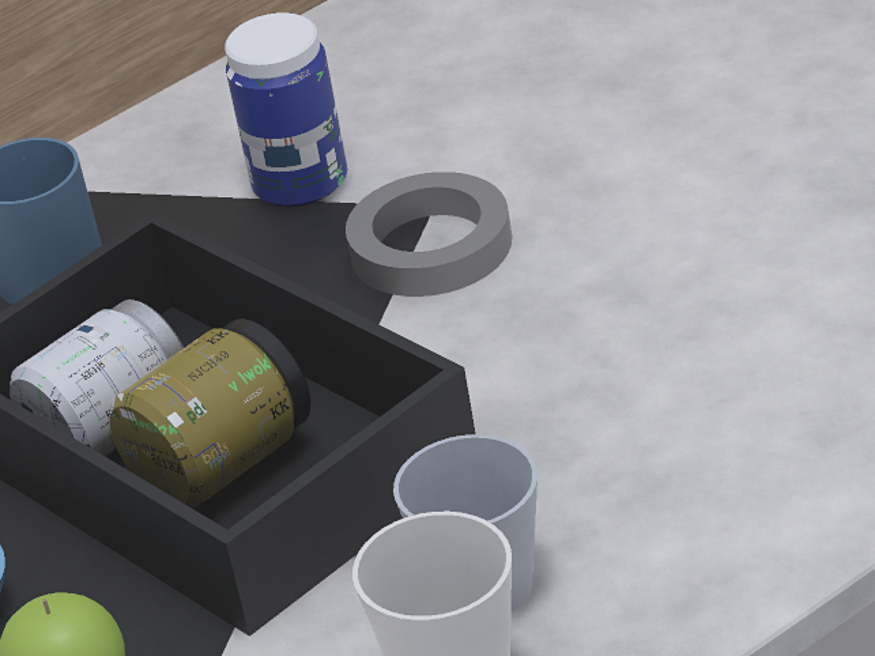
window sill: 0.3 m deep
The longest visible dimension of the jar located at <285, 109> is 0.14 m.
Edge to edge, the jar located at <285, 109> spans 0.07 m.
